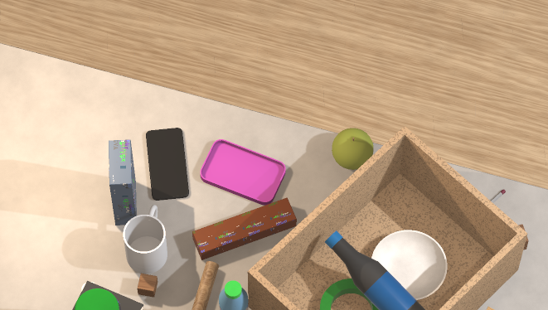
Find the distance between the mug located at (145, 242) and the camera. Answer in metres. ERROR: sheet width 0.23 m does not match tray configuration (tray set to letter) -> 4.22 m
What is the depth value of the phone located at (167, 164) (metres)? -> 4.29 m
